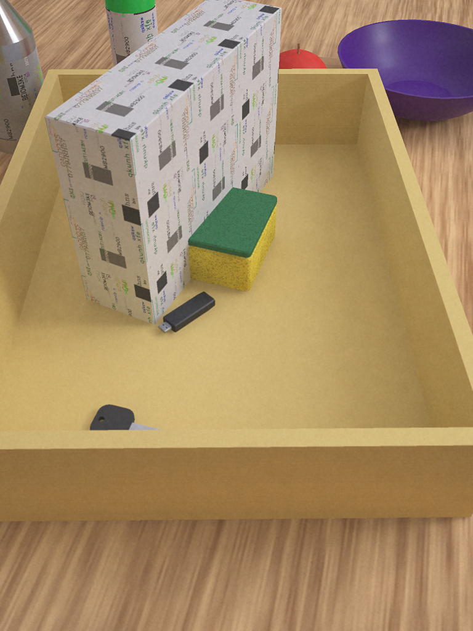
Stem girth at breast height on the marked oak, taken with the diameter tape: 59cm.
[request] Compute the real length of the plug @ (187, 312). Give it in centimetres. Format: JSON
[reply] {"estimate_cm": 4.6}
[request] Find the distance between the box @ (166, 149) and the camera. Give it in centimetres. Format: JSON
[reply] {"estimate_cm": 39.6}
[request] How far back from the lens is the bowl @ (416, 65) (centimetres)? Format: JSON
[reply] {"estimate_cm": 73.3}
